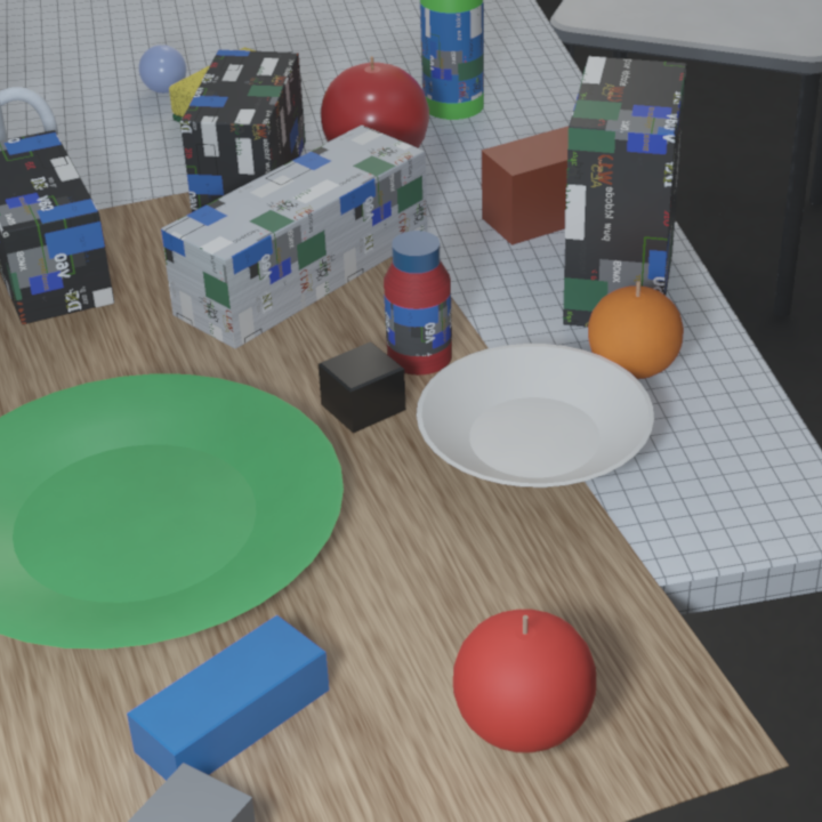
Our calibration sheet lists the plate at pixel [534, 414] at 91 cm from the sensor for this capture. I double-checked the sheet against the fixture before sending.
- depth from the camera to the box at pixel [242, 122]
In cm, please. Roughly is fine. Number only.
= 105
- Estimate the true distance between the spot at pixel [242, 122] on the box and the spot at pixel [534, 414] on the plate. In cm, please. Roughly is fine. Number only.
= 29
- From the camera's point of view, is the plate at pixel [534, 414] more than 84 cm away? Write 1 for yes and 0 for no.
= 1
